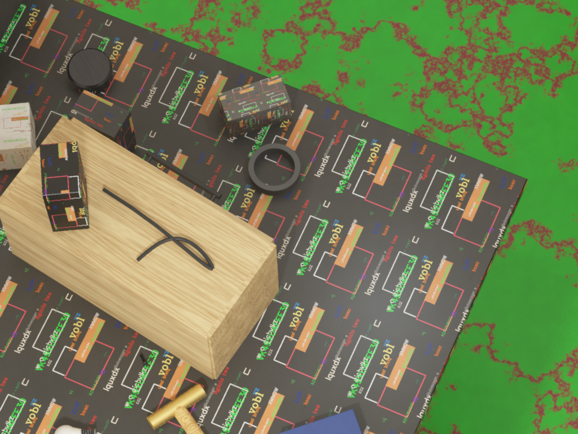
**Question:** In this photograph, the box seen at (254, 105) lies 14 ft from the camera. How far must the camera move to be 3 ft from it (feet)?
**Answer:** 11 ft.

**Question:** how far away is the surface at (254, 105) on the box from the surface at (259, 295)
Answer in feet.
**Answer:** About 1.3 ft.

